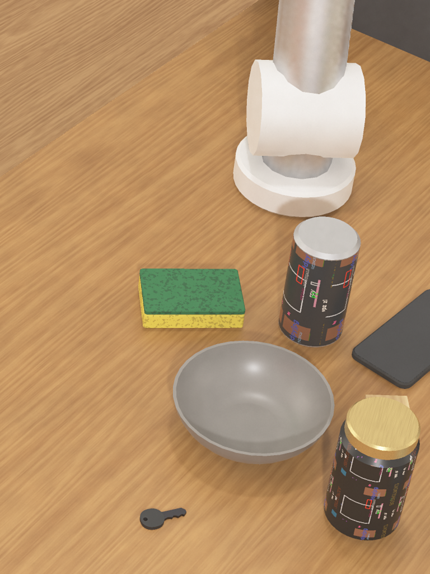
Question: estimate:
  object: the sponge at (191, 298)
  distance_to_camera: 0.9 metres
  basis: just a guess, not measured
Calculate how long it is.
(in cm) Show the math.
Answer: Depth: about 155.8 cm
Endpoints: (139, 298), (243, 298)
Size in pixels = 243 - 139 = 104 px
Focal length: about 1540 px
True size = depth * size in pixels / focal length = 155.8 * 104 / 1540 = 10.5 cm
